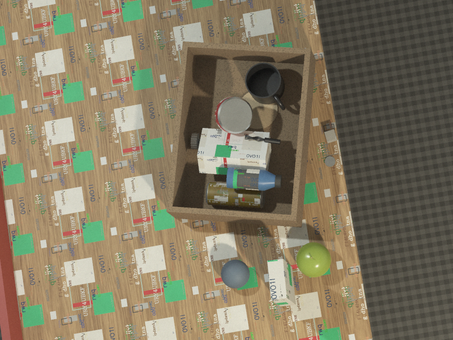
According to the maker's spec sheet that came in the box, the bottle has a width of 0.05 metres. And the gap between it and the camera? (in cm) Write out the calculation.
True size = 5.0 cm (as stated)
Opposite edges: (253, 189), (254, 169)
Size in the image = √((254 − 253)² + (189 − 169)²) = 20 px
Focal length ≈ 1800 px
Depth = focal length × true size ÷ size in the image = 1800 × 5.0 ÷ 20 = 450.0 cm
